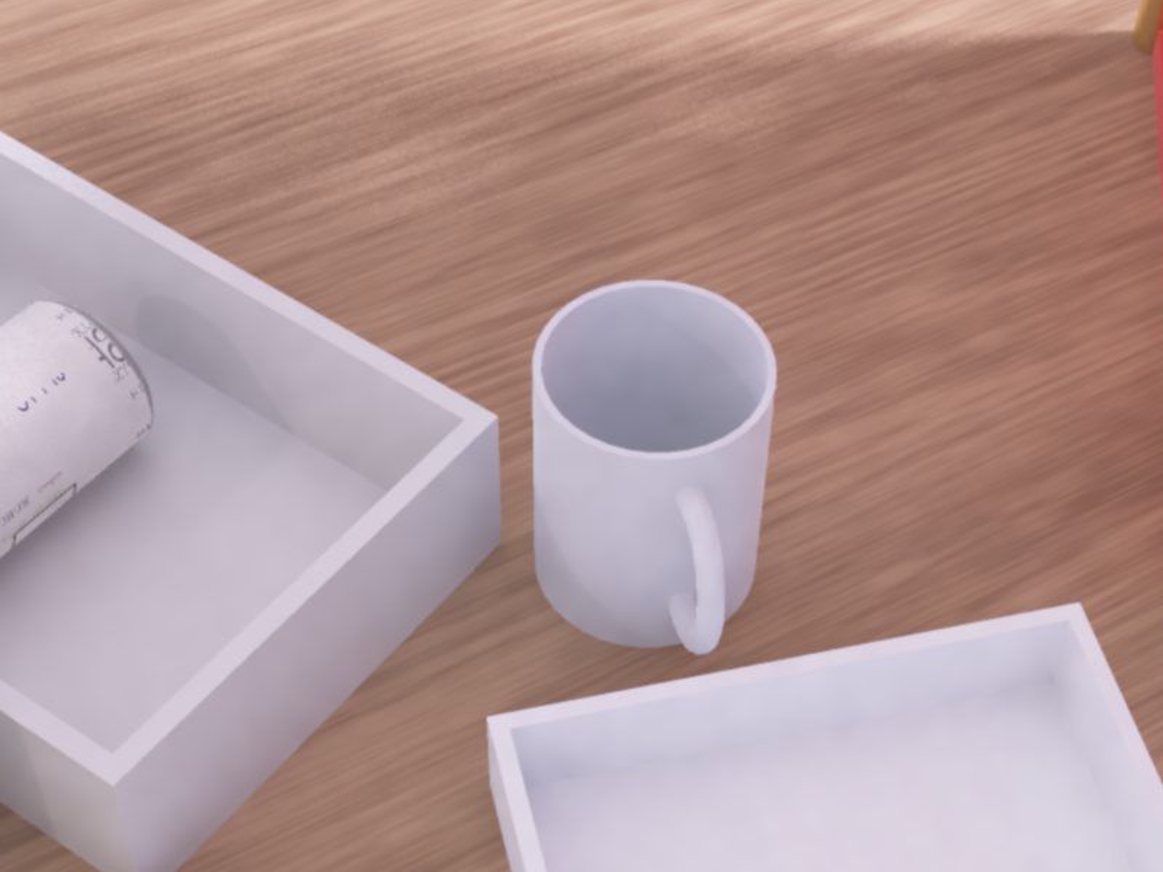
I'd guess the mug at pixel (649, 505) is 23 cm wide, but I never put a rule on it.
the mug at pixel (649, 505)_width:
8.4 cm
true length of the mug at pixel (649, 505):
13.9 cm
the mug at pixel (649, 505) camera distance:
80.9 cm
